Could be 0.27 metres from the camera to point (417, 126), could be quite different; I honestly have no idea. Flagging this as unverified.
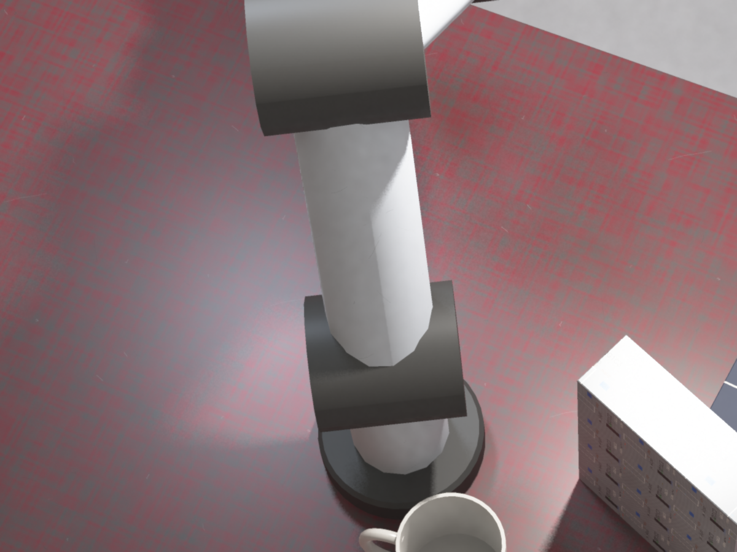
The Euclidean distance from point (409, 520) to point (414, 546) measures 0.06 metres.
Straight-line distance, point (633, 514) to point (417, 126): 0.44 metres.
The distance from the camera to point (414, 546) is 2.03 metres.
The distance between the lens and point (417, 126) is 2.23 metres.
